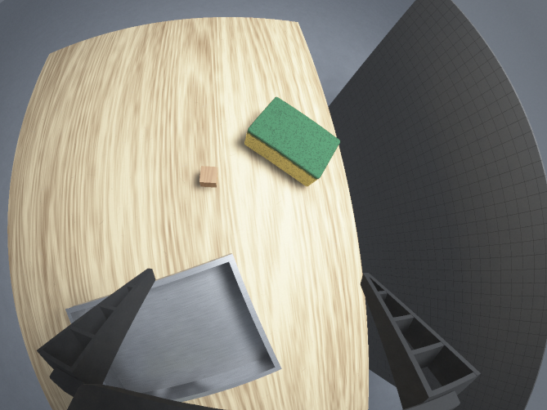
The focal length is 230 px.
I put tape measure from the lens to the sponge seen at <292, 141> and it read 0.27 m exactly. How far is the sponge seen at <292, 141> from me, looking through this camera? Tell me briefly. 0.27 m, going by the figure you gave.
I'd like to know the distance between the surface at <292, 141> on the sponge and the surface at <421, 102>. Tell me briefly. 0.353 m
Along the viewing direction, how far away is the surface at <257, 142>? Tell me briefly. 0.273 m from the camera.
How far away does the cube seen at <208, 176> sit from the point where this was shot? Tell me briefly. 0.26 m.
